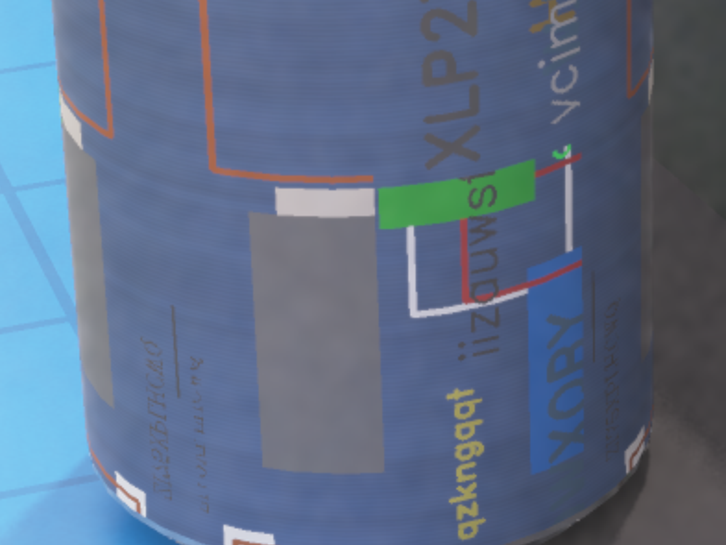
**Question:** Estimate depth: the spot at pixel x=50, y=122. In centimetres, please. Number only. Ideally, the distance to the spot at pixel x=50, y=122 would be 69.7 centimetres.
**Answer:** 50.5

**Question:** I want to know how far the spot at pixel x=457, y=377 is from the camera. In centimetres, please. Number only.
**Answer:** 37.3

